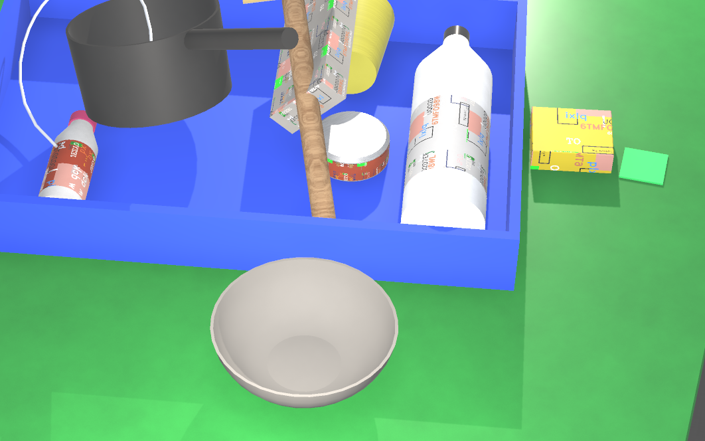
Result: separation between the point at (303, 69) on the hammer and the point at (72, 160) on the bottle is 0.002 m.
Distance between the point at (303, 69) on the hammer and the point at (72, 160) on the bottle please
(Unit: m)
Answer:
0.002 m can't be right. It looks like about 0.27 m.
